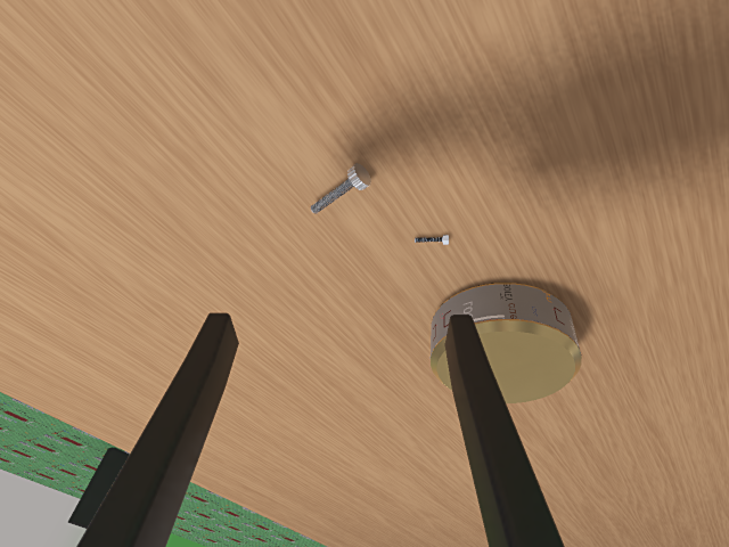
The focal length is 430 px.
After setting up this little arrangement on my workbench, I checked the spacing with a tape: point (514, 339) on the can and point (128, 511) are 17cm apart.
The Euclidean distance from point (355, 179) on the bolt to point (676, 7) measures 11.7cm.
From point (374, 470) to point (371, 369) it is 19cm.
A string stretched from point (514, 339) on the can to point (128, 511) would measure 17cm.
